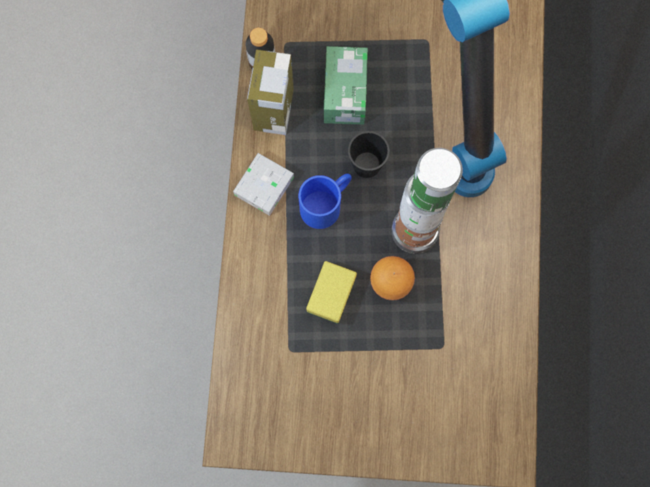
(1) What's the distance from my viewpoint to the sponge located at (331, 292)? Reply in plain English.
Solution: The sponge located at (331, 292) sits 1.73 metres from the camera.
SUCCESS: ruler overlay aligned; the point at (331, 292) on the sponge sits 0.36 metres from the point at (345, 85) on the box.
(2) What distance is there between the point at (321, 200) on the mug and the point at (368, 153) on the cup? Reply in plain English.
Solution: The 3D distance between the point at (321, 200) on the mug and the point at (368, 153) on the cup comes to 0.12 metres.
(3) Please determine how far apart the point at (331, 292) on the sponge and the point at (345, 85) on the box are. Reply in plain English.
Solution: Going straight from the point at (331, 292) on the sponge to the point at (345, 85) on the box covers 0.36 metres.
